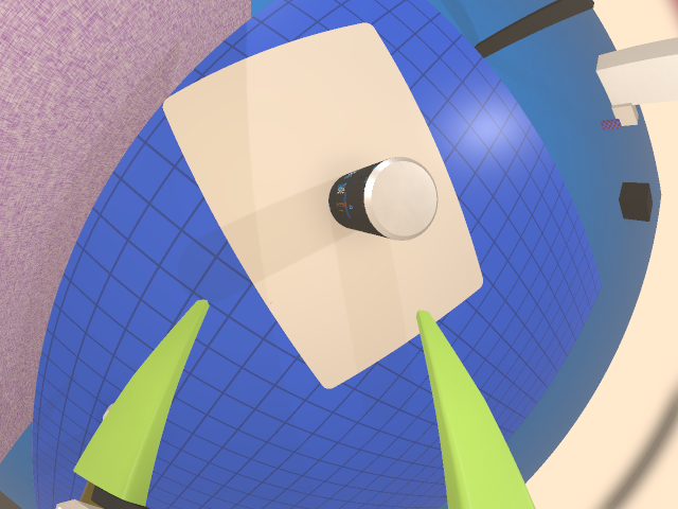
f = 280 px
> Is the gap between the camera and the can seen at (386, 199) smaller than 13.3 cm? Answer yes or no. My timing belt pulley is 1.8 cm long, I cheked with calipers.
No.
